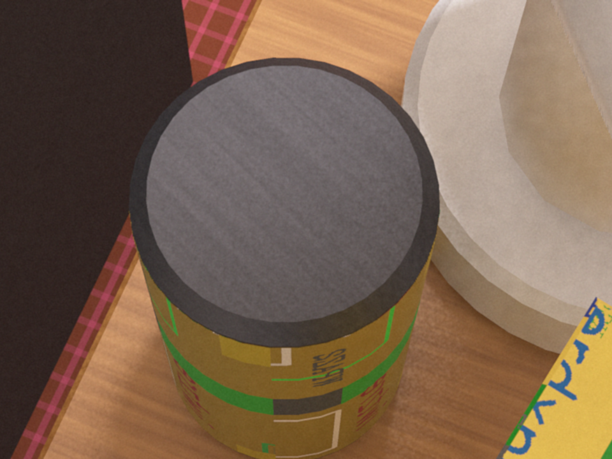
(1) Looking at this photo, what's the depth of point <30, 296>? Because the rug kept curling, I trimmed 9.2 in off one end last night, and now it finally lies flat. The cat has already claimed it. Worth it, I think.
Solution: Approx. 44.1 in
